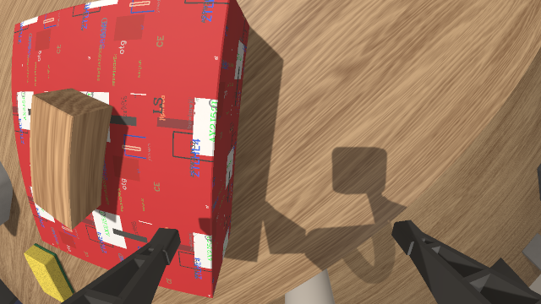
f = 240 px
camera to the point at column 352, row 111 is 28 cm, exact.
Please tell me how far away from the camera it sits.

28 cm.

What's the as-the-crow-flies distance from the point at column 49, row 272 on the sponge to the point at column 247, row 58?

Around 62 cm.

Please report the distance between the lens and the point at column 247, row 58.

Around 26 cm.

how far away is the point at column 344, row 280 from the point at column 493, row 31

Around 210 cm.

